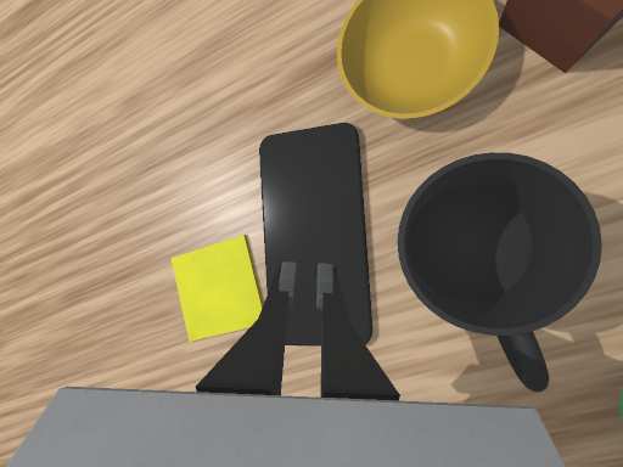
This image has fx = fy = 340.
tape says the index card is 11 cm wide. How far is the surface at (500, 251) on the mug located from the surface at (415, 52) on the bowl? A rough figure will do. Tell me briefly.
Looks like 14 cm.

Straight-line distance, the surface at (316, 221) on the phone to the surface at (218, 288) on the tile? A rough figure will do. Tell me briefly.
My estimate is 10 cm.

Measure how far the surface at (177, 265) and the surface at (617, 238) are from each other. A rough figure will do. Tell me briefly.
Close to 30 cm.

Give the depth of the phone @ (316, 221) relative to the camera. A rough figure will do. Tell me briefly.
It's 24 cm away.

